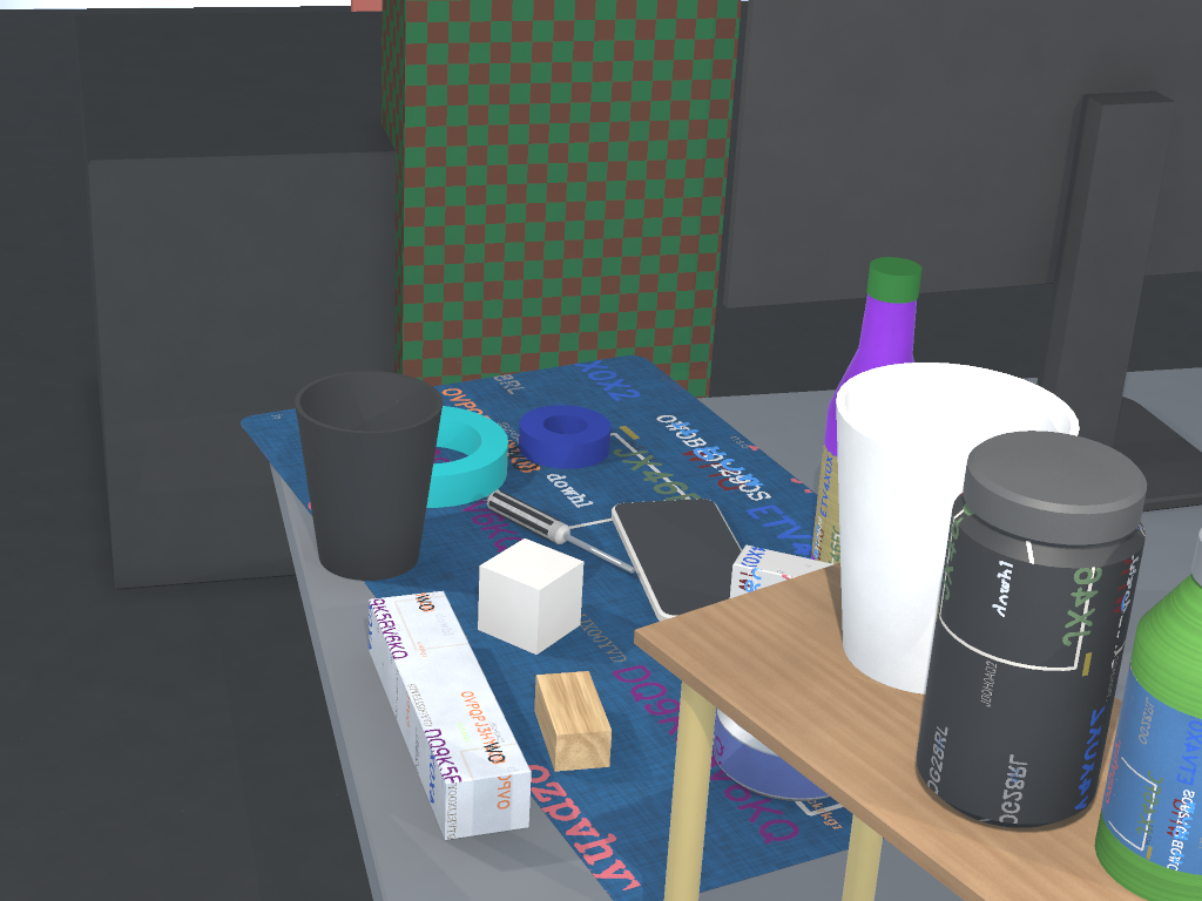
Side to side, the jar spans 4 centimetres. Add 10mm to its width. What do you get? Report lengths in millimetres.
50mm
